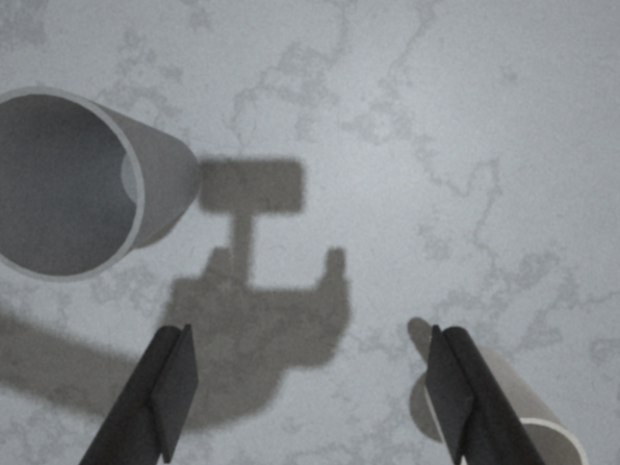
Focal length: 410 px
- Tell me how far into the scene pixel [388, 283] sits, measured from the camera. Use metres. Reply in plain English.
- It's 0.286 m away.
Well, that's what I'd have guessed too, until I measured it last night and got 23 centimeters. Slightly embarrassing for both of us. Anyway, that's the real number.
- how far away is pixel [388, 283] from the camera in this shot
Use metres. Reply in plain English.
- 0.23 m, going by the figure you gave.
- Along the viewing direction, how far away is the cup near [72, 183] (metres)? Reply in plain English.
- 0.187 m.
